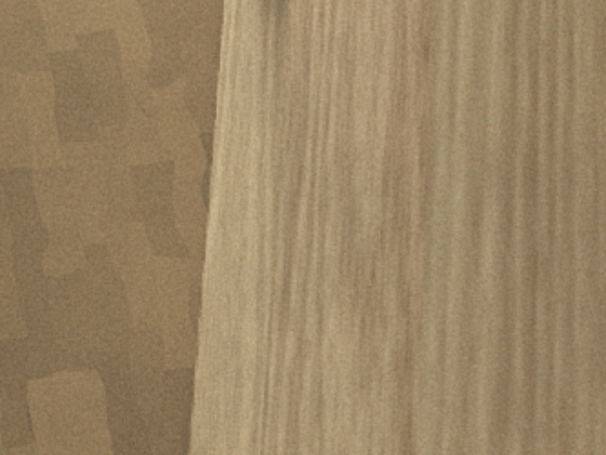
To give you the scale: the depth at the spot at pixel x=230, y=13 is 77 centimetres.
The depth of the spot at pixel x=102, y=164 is 75 centimetres.
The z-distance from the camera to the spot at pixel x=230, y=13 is 77 centimetres.
